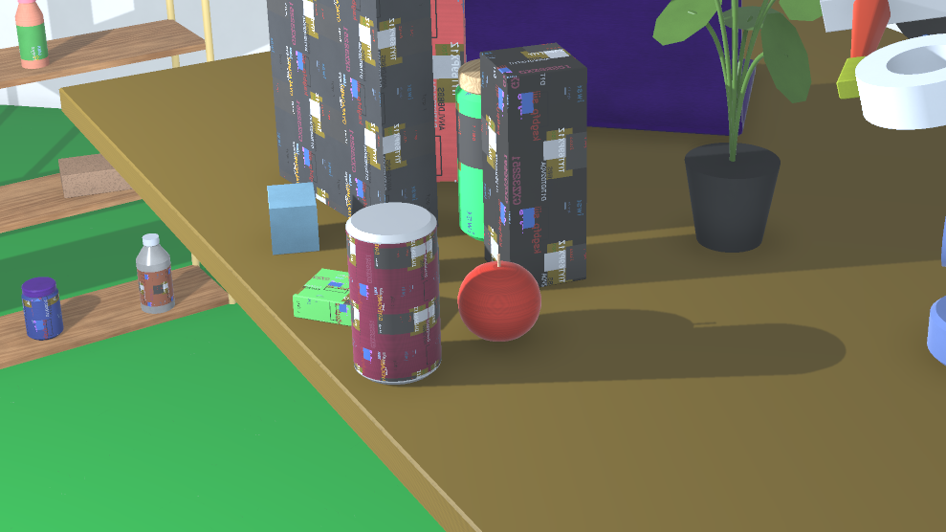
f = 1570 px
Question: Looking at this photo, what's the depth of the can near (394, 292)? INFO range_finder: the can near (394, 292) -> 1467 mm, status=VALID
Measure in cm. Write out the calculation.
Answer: Distance = 146.7 cm (given)
There's nothing to calculate: the depth is 146.7 cm.
